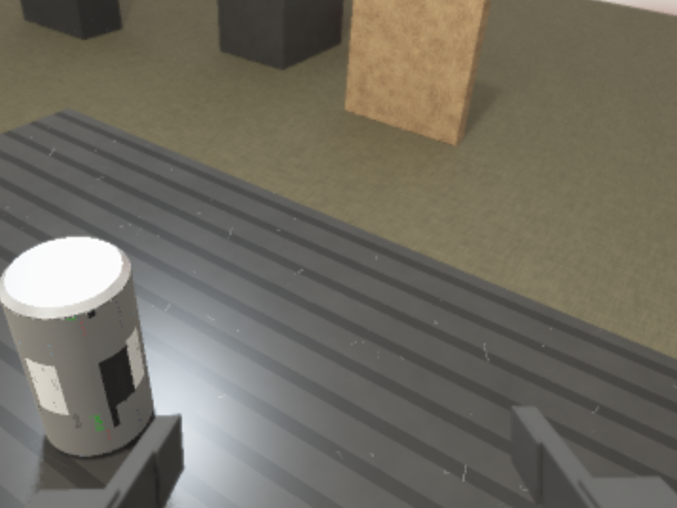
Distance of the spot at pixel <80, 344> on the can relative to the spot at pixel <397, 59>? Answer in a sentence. From the spot at pixel <80, 344> on the can to the spot at pixel <397, 59> it is 2004mm.
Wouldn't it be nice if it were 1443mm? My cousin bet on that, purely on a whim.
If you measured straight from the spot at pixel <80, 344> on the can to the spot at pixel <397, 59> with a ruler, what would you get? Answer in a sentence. Going straight from the spot at pixel <80, 344> on the can to the spot at pixel <397, 59> covers 2004mm.
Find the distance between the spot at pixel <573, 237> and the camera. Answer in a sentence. The camera sees the spot at pixel <573, 237> at a depth of 1783mm.
